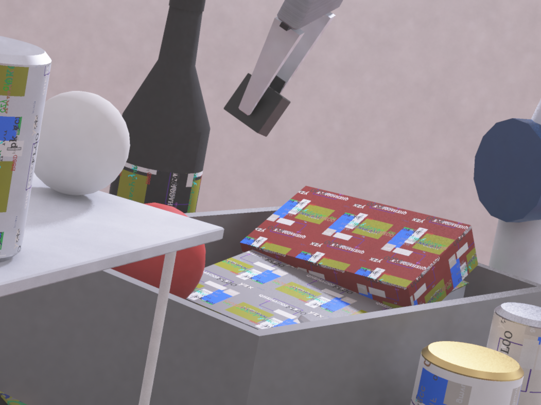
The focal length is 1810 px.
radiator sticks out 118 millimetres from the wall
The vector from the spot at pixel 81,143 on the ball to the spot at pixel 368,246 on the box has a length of 427 millimetres.
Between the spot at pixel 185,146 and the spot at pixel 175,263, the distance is 203 millimetres.
